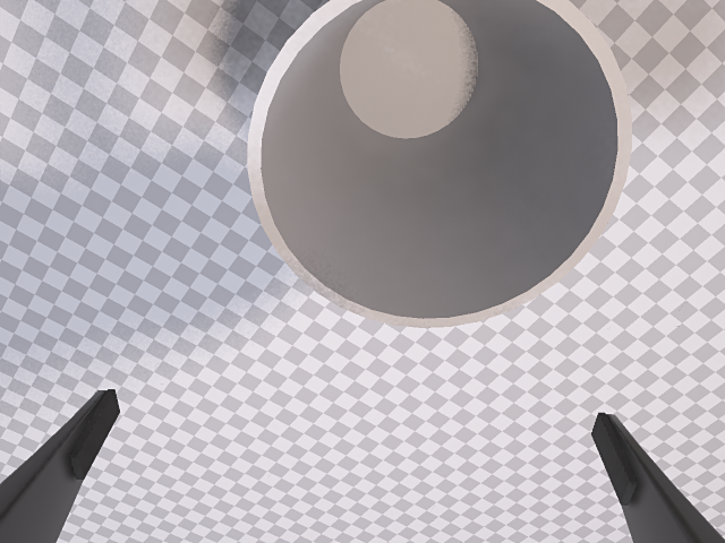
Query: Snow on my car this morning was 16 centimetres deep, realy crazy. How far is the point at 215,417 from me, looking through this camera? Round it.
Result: 33 centimetres
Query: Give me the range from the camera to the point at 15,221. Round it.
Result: 26 centimetres
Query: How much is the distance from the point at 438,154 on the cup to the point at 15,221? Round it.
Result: 19 centimetres
